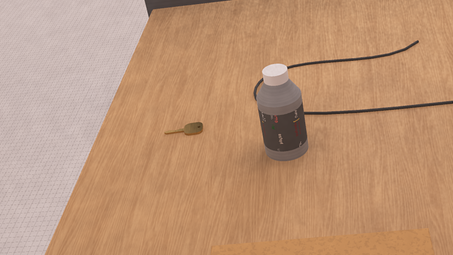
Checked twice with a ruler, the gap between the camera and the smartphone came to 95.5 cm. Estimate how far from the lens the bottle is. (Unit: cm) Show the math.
Physical size ≈ 5.3 cm
Opposite edges: (259, 115), (303, 109)
Size in the image = √((303 - 259)² + (115 - 109)²) = 44 px
Focal length ≈ 760 px
Depth = focal length · physical size / size in the image = 760 · 5.3 / 44 = 91.5 cm
